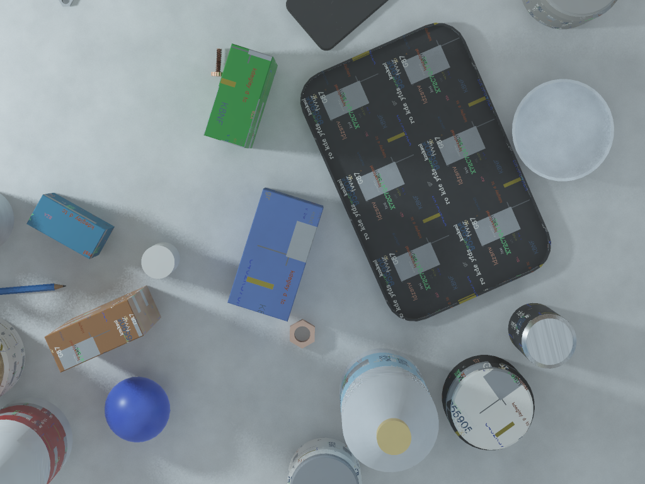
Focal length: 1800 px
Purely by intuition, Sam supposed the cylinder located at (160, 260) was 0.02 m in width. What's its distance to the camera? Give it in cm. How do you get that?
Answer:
True size: about 3.9 cm
Opposite edges: (146, 273), (173, 246)
Size in pixels = sqrt((173 - 146)^2 + (273 - 246)^2) = 38 px
Depth = focal length * true size / size in pixels = 1800 * 3.9 / 38 = 184.7 cm
